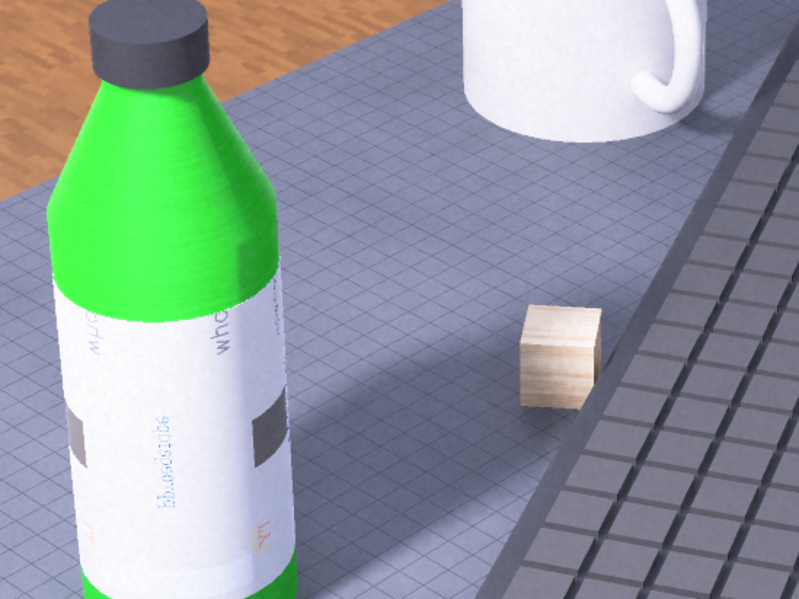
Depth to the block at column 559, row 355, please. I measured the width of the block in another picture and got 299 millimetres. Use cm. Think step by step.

Physical span ≈ 2.5 cm
Edges: (520, 356), (600, 356)
Span in pixels = 600 − 520 = 80 px
Focal length ≈ 3070 px
Distance = focal length × physical span ÷ span in pixels = 3070 × 2.5 ÷ 80 = 95.9 cm
